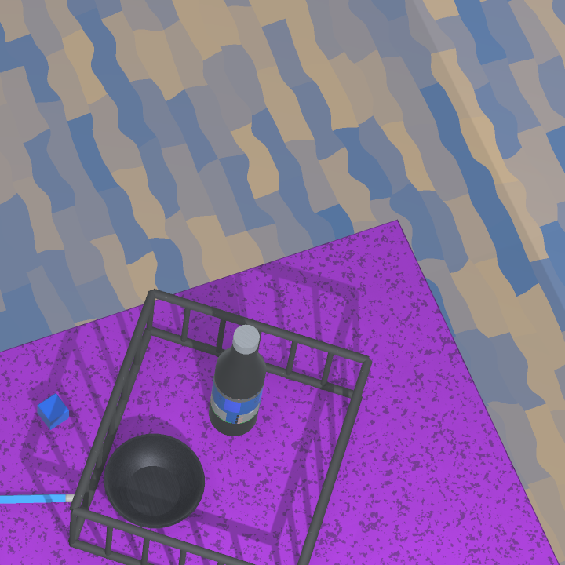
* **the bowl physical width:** 0.12 metres.
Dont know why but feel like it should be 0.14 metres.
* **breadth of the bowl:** 0.12 metres.
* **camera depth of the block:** 3.44 metres.
